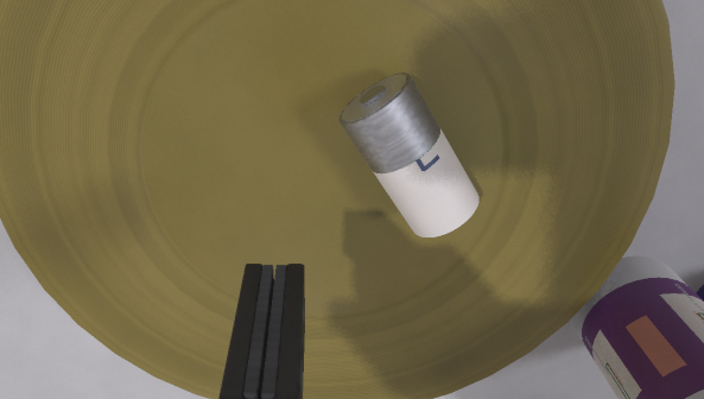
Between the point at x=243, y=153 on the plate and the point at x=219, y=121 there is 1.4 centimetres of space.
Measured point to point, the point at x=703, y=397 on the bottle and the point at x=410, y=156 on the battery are 11.5 centimetres apart.
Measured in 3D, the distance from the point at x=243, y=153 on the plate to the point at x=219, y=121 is 1.4 centimetres.
